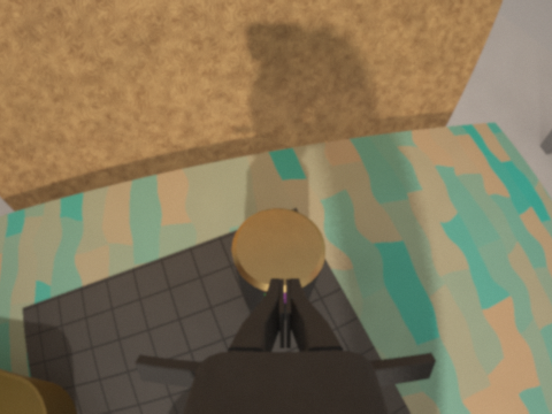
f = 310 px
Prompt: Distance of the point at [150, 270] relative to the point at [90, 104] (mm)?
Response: 288 millimeters.

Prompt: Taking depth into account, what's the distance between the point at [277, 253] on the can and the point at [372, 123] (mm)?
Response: 489 millimeters.

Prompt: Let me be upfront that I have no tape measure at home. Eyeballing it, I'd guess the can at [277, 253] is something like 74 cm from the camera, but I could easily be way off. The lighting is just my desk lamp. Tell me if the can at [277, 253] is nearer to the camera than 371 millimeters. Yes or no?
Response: Yes.

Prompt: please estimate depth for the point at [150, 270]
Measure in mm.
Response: 335 millimeters.

